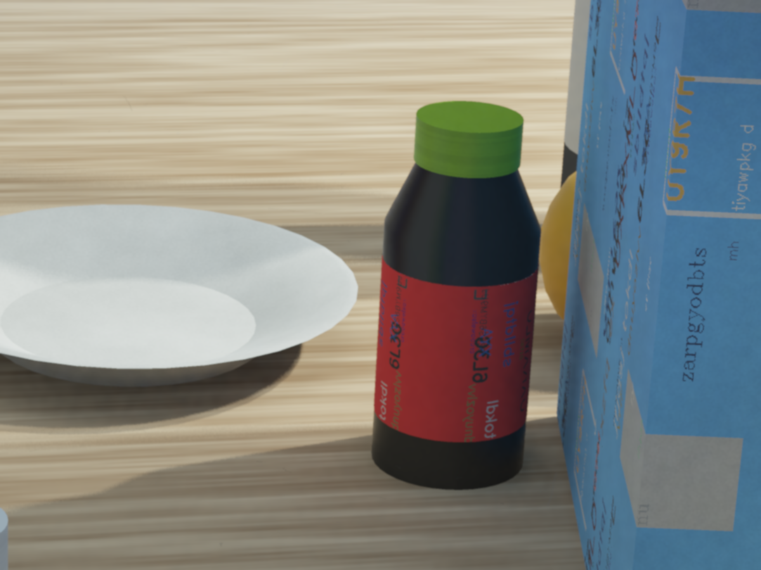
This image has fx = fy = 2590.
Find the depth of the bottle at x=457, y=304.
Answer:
Roughly 0.715 m
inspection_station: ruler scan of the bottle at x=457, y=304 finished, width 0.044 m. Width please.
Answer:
0.044 m
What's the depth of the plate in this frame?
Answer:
Roughly 0.855 m
